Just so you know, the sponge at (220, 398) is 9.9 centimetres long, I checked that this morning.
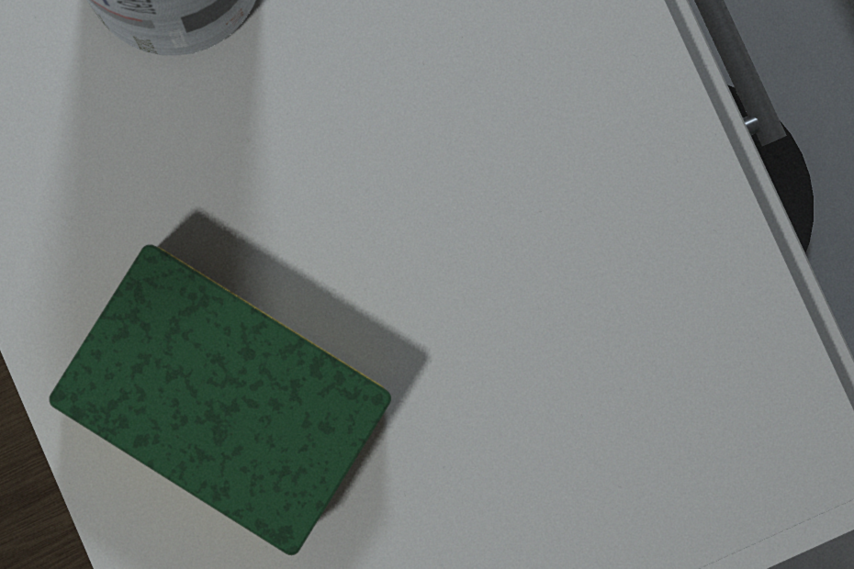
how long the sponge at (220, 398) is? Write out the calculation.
Real span ≈ 9.9 cm (from the question)
No estimate is needed, so the answer is 9.9 cm.
